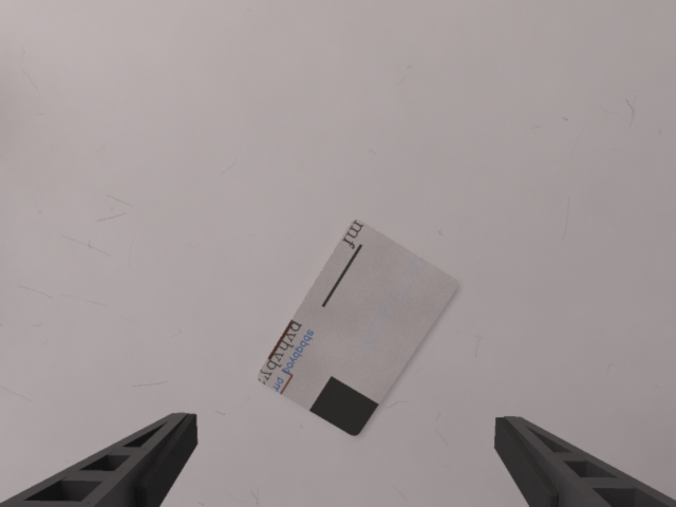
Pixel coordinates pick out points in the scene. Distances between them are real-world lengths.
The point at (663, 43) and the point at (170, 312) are 0.233m apart.
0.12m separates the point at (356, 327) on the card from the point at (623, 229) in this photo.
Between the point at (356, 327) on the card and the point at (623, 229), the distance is 0.12m.
